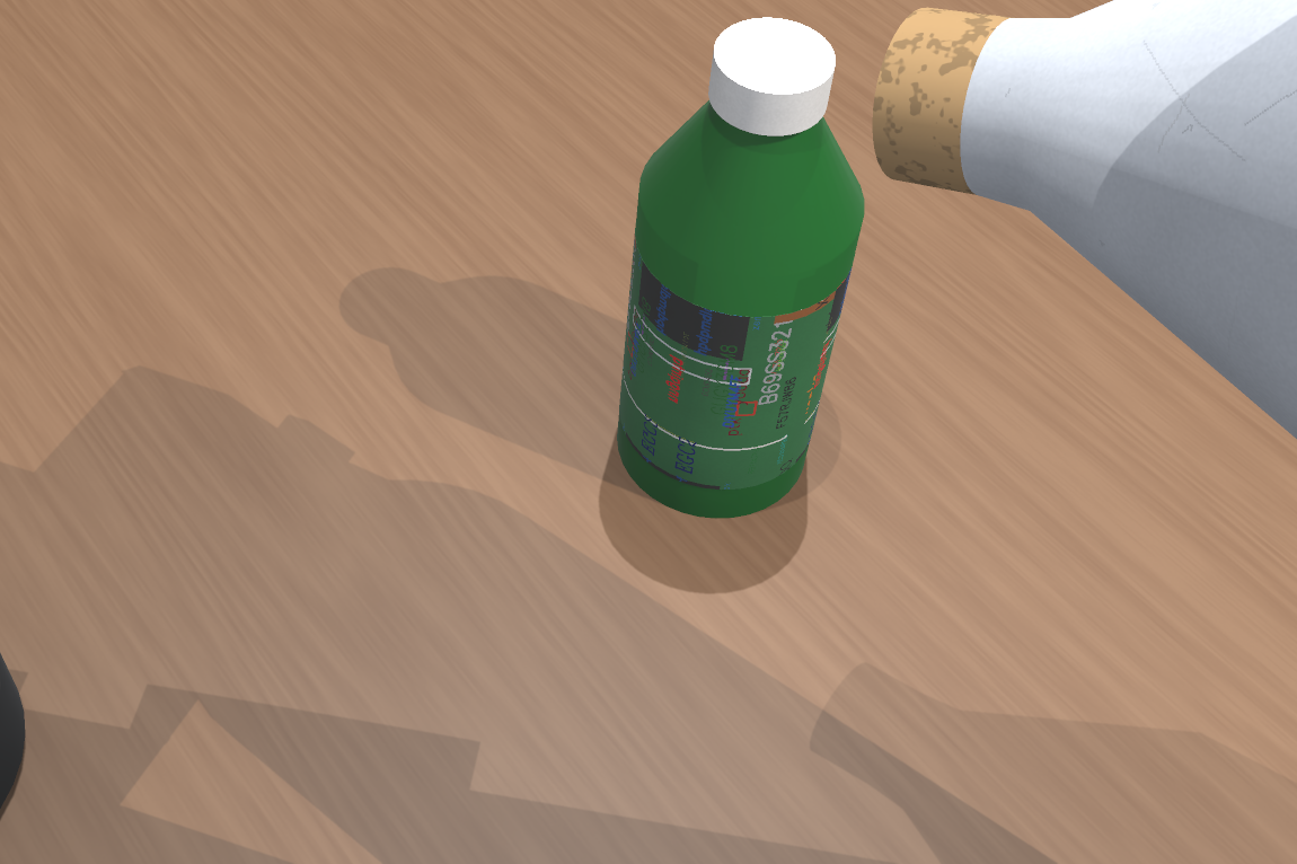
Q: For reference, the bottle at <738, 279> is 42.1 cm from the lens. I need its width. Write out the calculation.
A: Depth ~ 42.1 cm (as stated)
Endpoints: (634, 243), (845, 292)
Size in the image = sqrt((845 - 634)**2 + (292 - 243)**2) = 217 px
Focal length ~ 1570 px
Real size = depth * size in the image / focal length = 42.1 * 217 / 1570 = 5.8 cm
